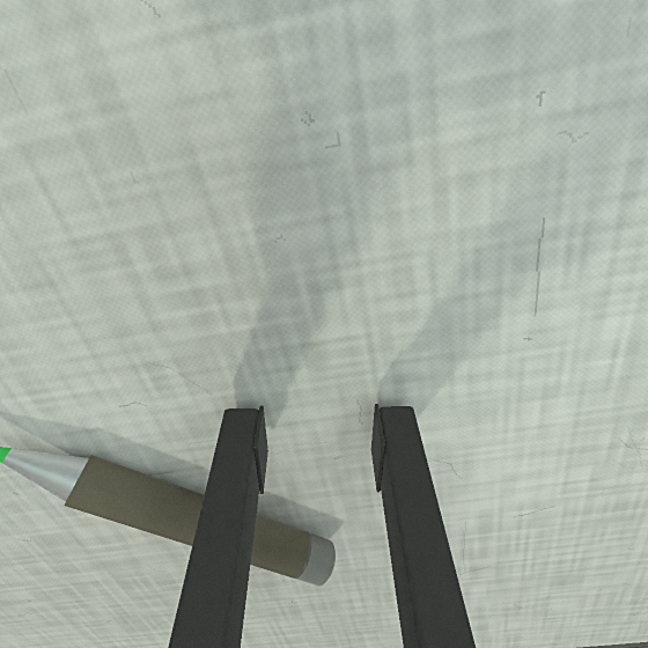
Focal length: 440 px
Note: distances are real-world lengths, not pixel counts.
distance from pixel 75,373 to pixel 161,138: 72 millimetres.
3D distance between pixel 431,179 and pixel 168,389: 91 millimetres.
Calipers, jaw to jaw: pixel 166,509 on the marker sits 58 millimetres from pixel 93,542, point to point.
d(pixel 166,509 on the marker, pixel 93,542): 58 millimetres.
